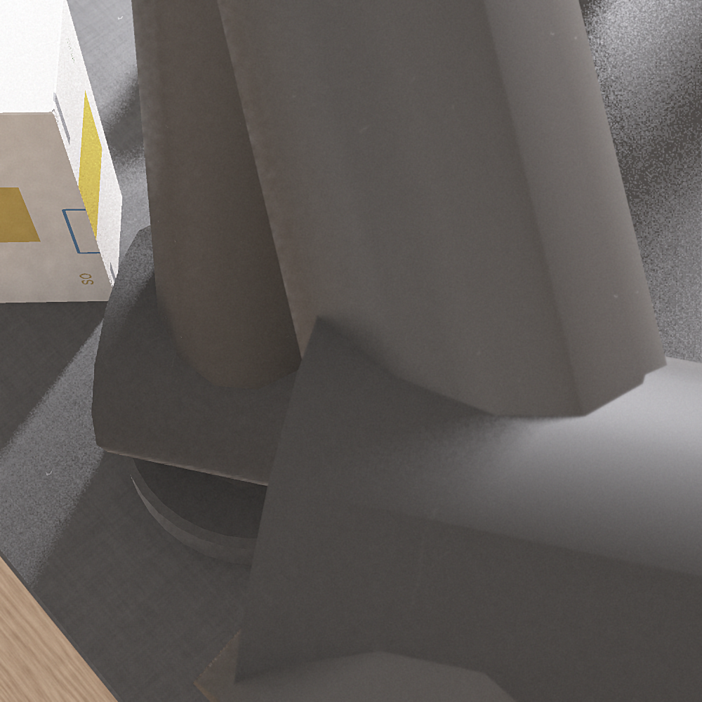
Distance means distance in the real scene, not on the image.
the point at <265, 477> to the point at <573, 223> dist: 325 mm
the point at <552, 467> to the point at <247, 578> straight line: 413 mm
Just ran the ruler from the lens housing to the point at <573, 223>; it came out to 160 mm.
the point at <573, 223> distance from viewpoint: 160 mm
